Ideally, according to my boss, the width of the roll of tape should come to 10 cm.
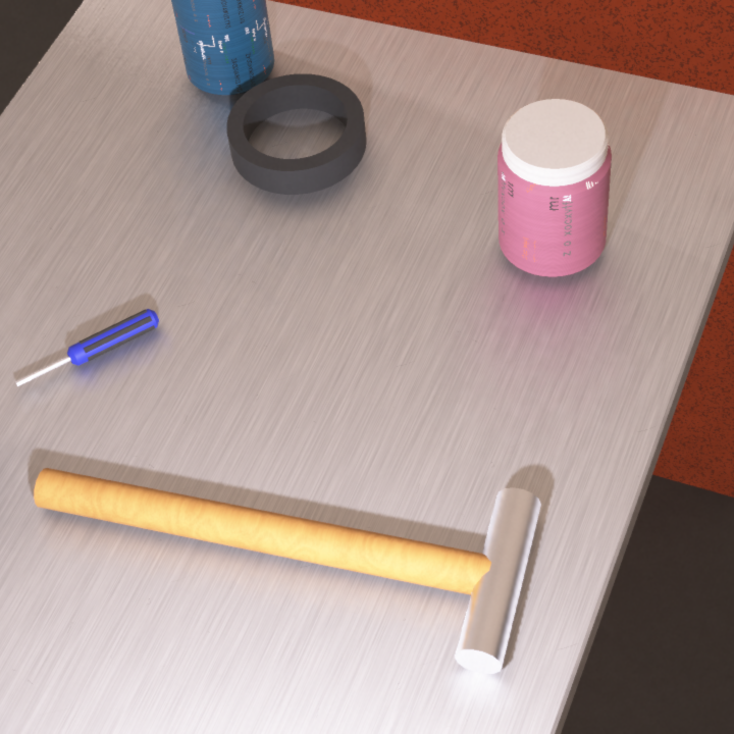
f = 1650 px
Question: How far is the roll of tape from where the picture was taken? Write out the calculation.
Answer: Physical size ≈ 9.8 cm
Endpoints: (228, 142), (363, 125)
Size in the image = sqrt((363 - 228)^2 + (142 - 125)^2) = 136 px
Distance = focal length * physical size / size in the image = 1650 * 9.8 / 136 = 118.9 cm
